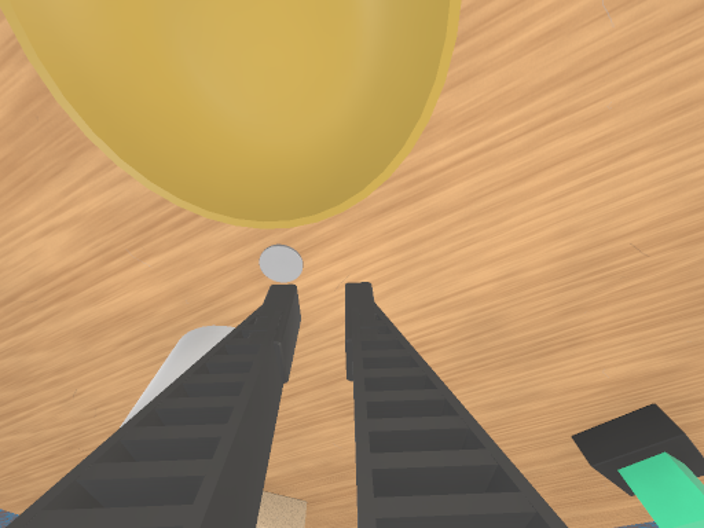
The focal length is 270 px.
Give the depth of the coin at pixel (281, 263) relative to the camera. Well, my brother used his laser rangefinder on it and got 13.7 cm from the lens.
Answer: 13.7 cm
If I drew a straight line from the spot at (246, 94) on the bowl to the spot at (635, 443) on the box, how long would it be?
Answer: roughly 33.9 cm
